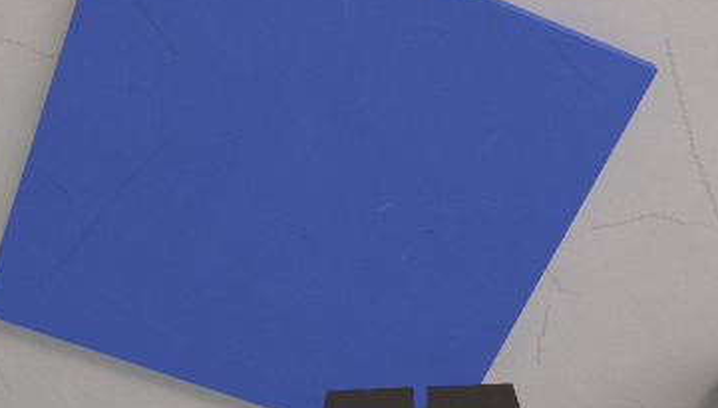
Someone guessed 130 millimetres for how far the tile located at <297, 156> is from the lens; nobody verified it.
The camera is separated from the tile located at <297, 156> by 174 millimetres.
